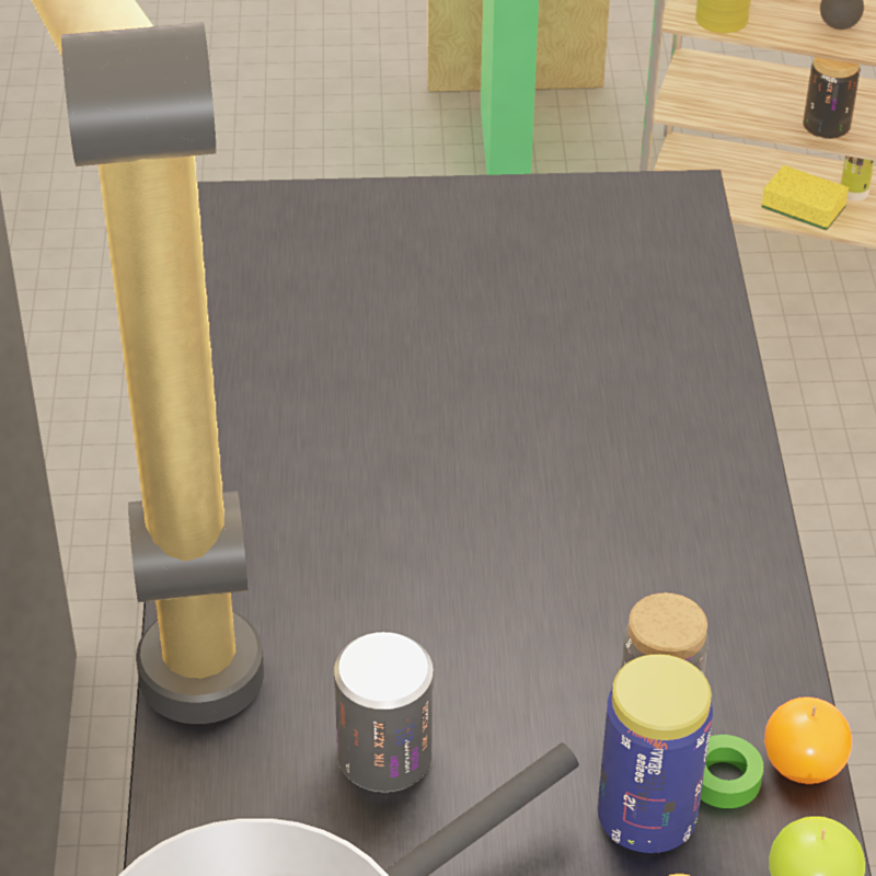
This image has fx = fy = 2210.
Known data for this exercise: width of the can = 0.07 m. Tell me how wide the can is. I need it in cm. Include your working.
Physical size = 7.0 cm (given)
There's nothing to calculate: the width is 7.0 cm.
